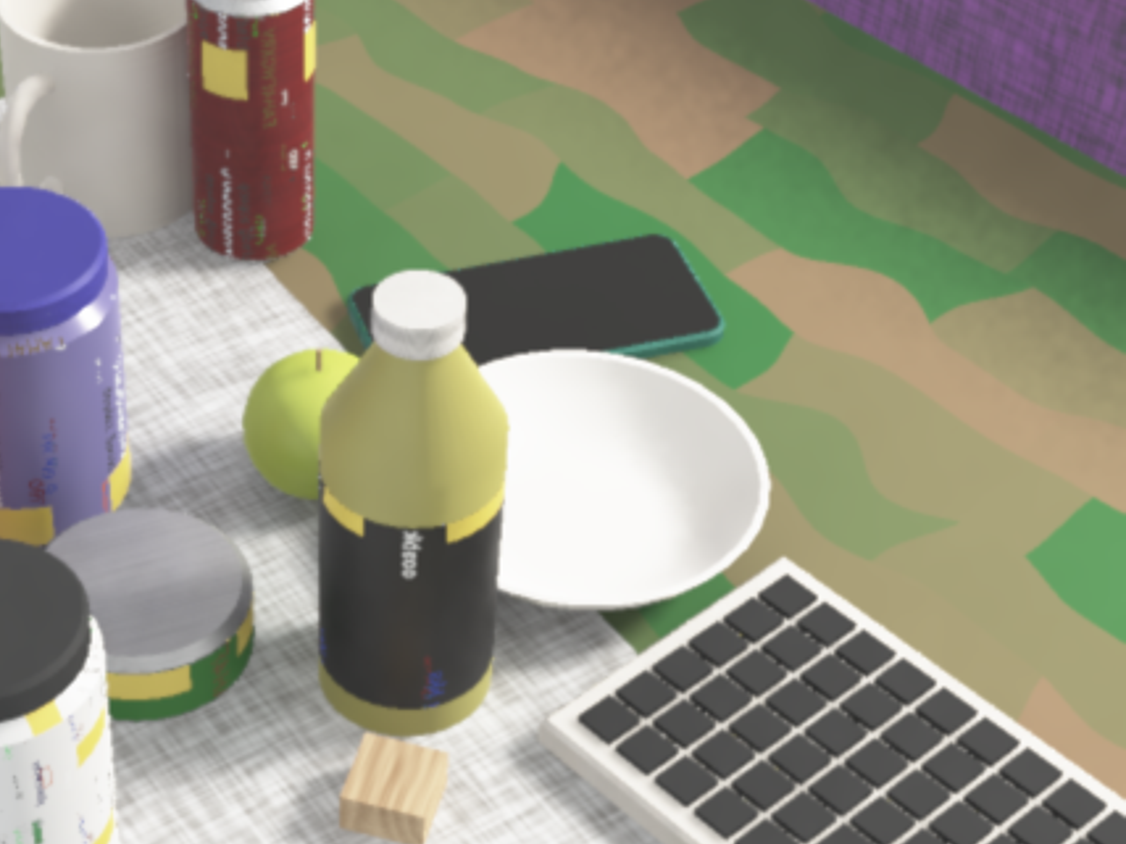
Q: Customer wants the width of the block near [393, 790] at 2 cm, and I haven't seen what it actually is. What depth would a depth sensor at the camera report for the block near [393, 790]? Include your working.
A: Real size ≈ 3.4 cm
Edge pixels: (347, 779), (441, 801)
Size in the image = √((441 − 347)² + (801 − 779)²) = 97 px
Focal length ≈ 2600 px
Depth = focal length × real size ÷ size in the image = 2600 × 3.4 ÷ 97 = 91.1 cm
